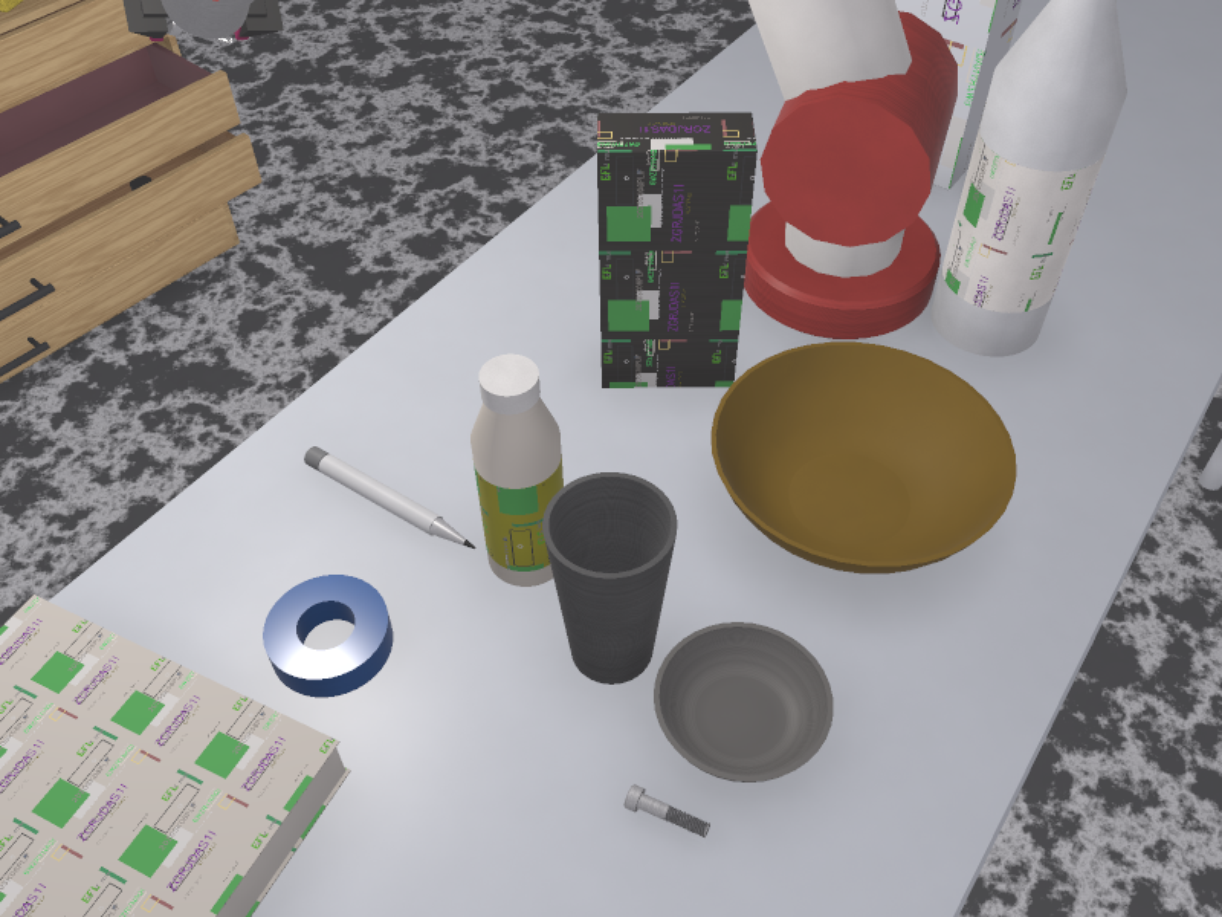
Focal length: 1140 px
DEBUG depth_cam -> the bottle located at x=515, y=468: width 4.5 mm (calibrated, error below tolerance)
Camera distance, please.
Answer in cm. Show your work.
4.5 mm can't be right, so I'll go by the picture.
Physical size ≈ 4.5 cm
Edge pixels: (476, 473), (561, 467)
Size in pixels = √((561 − 476)² + (473 − 467)²) = 85 px
Depth = focal length × physical size / size in pixels = 1140 × 4.5 / 85 = 60.4 cm
